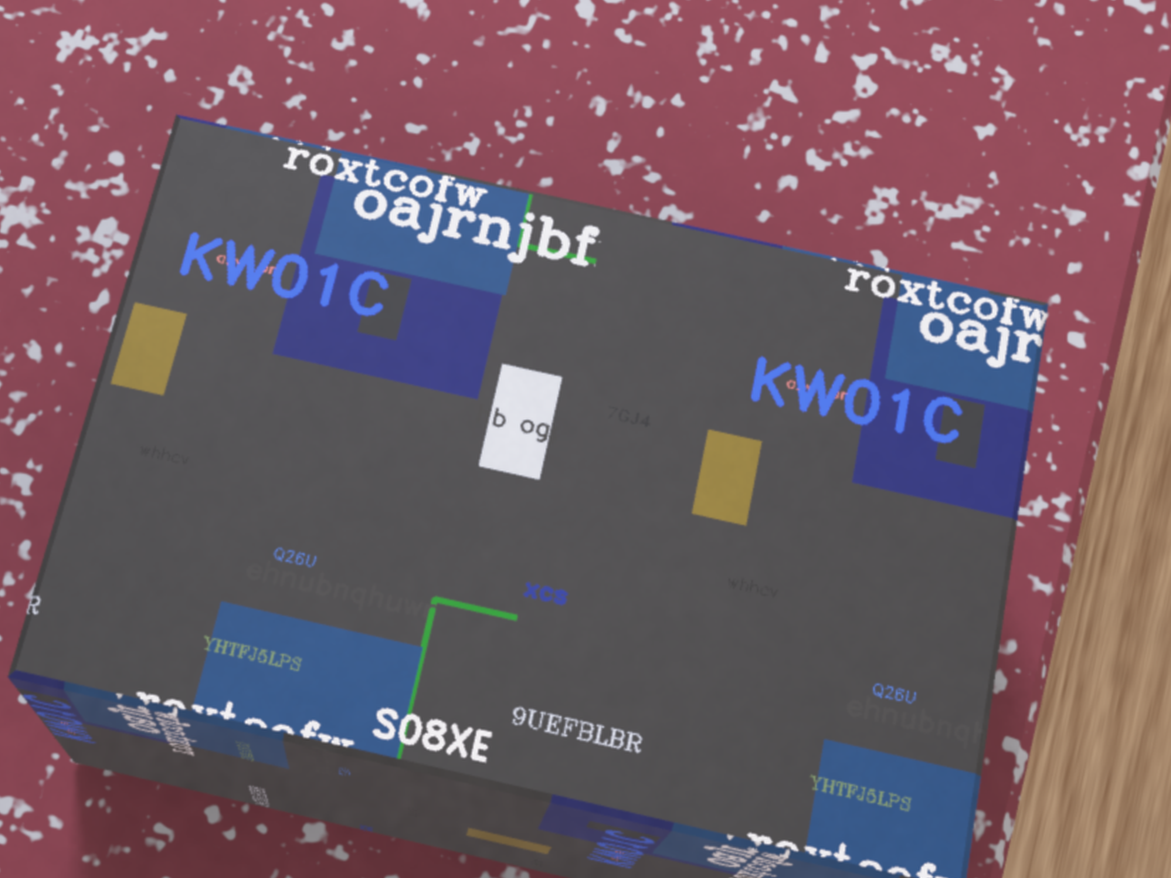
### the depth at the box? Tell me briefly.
Somewhere near 23 cm.

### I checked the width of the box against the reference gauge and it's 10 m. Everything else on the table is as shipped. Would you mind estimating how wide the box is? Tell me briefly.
Roughly 10 cm. The 10 m figure must have the wrong number or unit.

